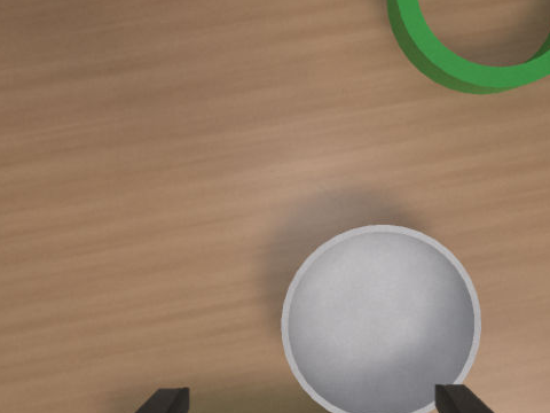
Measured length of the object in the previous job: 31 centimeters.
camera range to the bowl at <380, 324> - 26.8 centimeters
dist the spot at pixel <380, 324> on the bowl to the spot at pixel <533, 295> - 7.8 centimeters
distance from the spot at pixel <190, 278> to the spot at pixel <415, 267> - 10.9 centimeters
